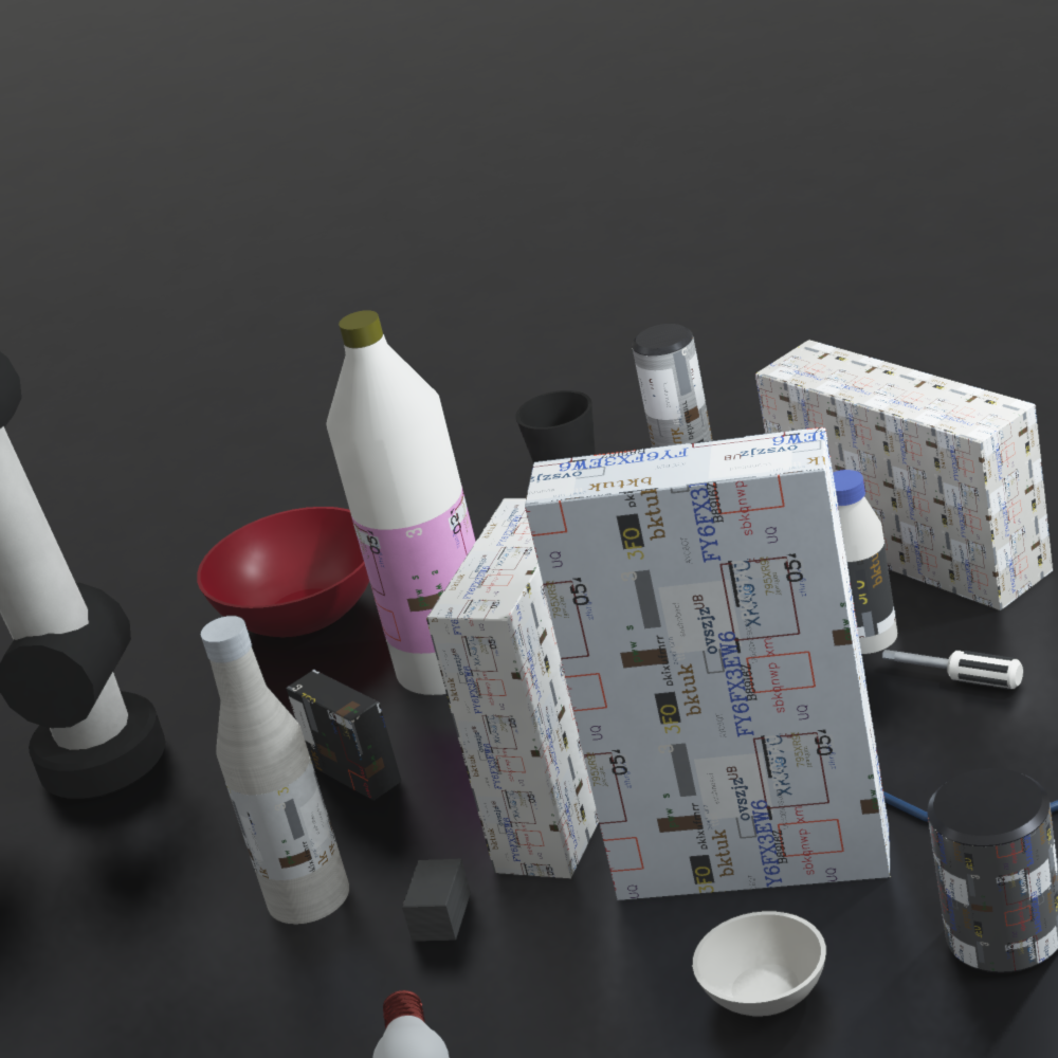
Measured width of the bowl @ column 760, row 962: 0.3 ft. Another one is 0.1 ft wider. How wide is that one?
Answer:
That would be 0.4 ft.
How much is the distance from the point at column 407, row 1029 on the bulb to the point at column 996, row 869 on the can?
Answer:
1.4 ft
